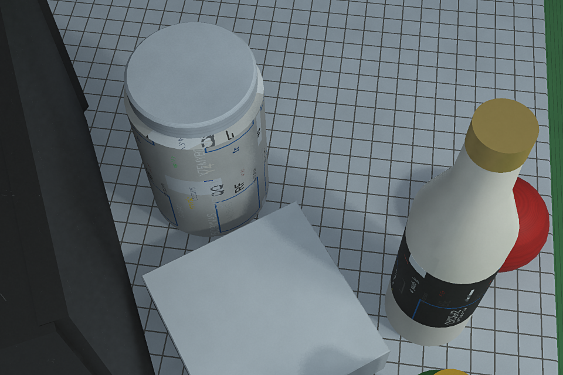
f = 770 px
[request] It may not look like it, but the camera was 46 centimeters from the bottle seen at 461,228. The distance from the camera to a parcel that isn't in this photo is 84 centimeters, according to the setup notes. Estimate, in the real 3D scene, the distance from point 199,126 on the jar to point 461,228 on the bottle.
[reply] 18.7 centimeters.
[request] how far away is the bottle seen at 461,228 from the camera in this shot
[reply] 46 centimeters.
